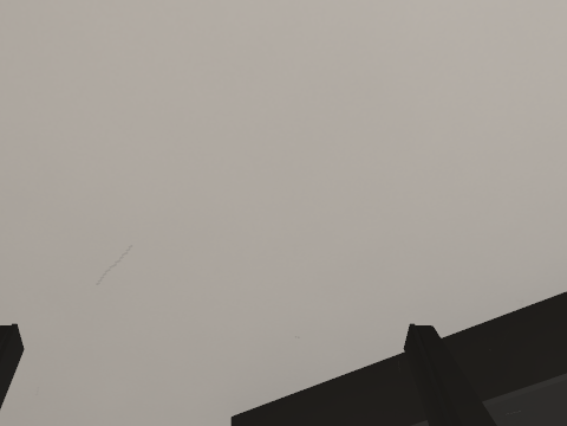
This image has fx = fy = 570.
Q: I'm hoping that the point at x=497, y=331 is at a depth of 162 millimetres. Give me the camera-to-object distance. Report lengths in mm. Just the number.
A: 139
